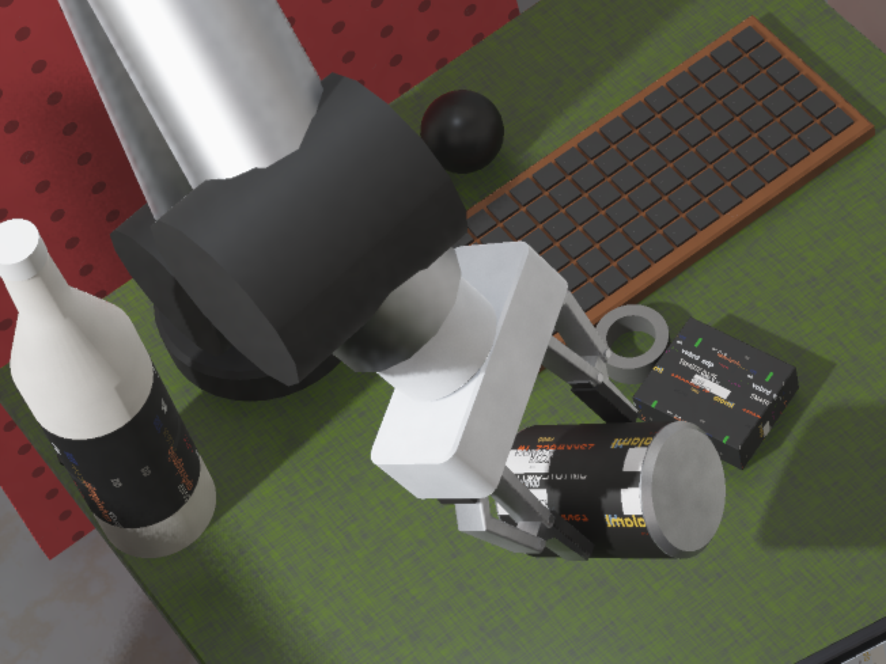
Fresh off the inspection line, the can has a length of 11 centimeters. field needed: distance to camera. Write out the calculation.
True span = 11.0 cm (as stated)
Edges: (530, 490), (724, 490)
Apparent span = 724 - 530 = 194 px
Focal length ≈ 2690 px
Depth = focal length × true span / apparent span = 2690 × 11.0 / 194 = 152.5 cm
